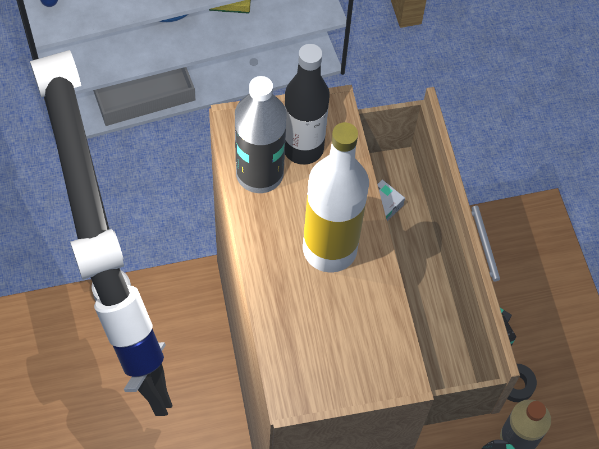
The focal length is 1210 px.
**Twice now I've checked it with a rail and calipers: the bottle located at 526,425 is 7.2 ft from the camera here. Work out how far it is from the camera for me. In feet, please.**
7.2 ft

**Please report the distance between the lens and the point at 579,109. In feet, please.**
~12.1 ft

